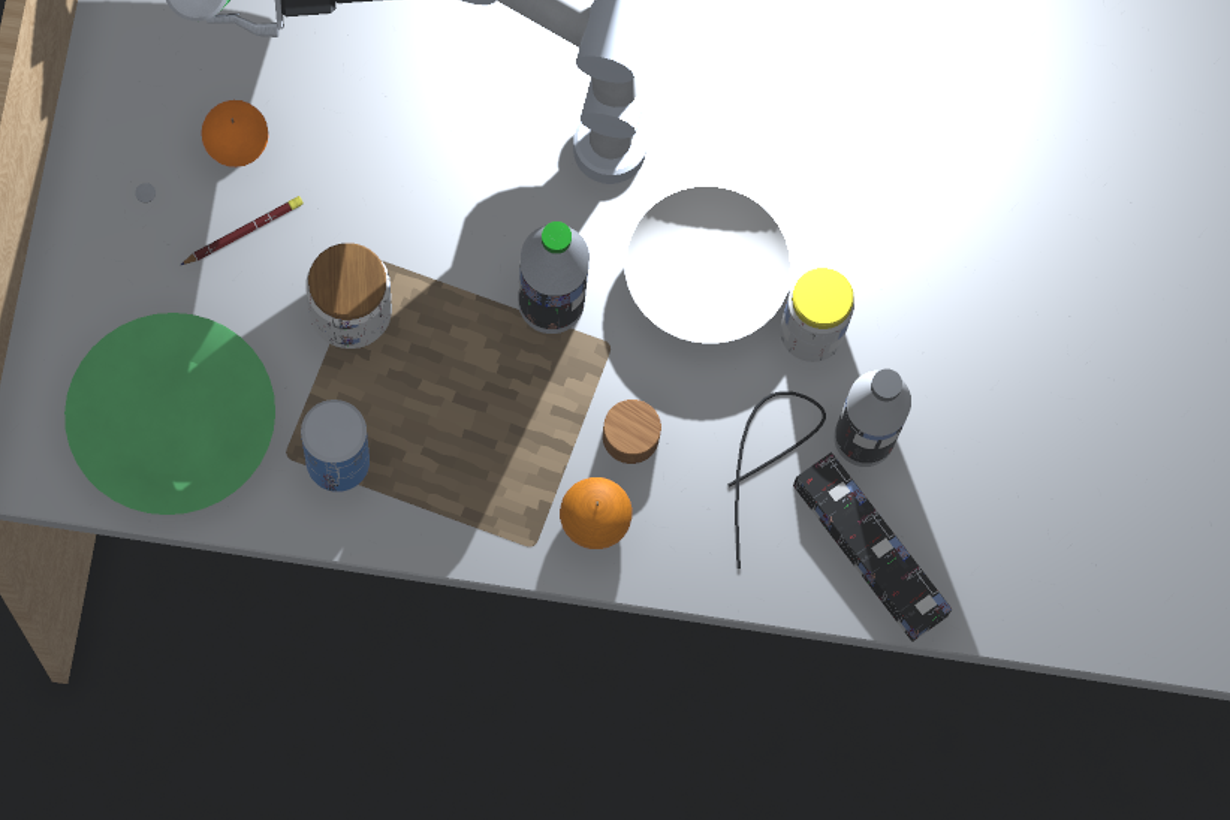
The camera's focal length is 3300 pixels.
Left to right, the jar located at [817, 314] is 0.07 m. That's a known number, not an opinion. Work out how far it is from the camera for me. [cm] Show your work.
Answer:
Physical size = 7.0 cm (from the question)
Opposite edges: (787, 304), (847, 324)
Apparent size = √((847 − 787)² + (324 − 304)²) = 63 px
Distance from the camera = focal length × physical size / apparent size = 3300 × 7.0 / 63 = 366.7 cm
